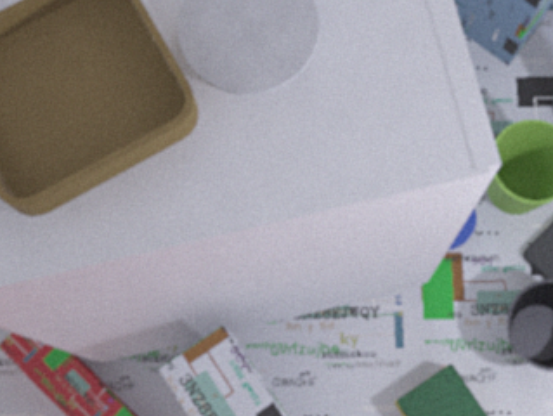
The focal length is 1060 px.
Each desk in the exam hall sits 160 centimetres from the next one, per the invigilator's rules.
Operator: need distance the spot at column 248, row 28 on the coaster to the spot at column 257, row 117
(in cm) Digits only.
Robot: 5.6
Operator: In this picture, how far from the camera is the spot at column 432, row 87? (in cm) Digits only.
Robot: 64
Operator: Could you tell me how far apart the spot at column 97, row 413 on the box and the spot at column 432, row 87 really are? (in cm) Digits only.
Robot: 55.7
